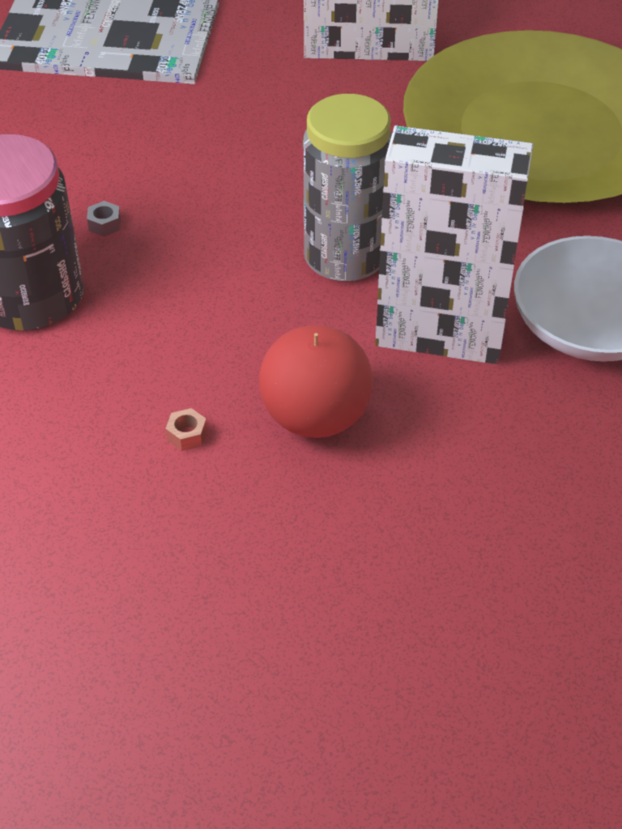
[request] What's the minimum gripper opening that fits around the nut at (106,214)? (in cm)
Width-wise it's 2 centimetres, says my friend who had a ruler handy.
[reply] 2
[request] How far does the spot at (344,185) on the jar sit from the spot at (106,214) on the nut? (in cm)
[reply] 17.1
